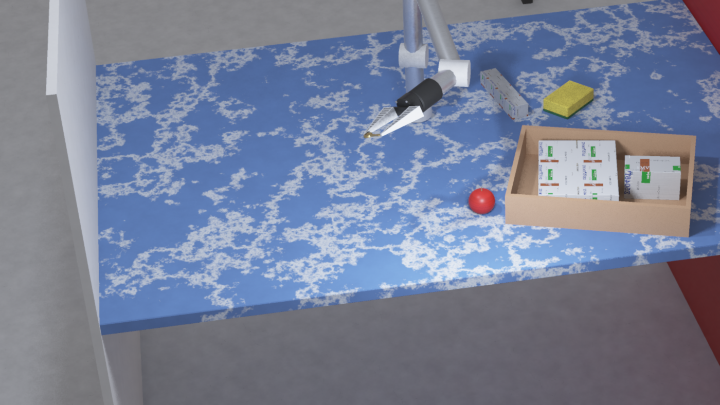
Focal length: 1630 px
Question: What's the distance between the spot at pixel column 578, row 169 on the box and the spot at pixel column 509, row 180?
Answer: 0.5 feet

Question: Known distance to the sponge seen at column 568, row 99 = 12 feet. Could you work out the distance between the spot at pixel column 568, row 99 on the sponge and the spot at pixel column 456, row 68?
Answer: 1.5 feet

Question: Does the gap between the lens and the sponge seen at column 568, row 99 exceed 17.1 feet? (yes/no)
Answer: No

